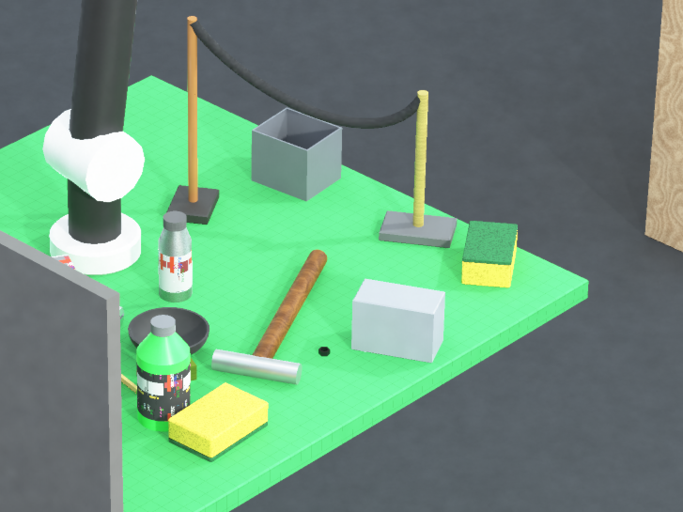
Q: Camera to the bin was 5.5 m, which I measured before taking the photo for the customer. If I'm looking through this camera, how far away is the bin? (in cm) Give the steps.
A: Depth: about 550.0 cm (your figure)
No estimate is needed, so the answer is 550.0 cm.
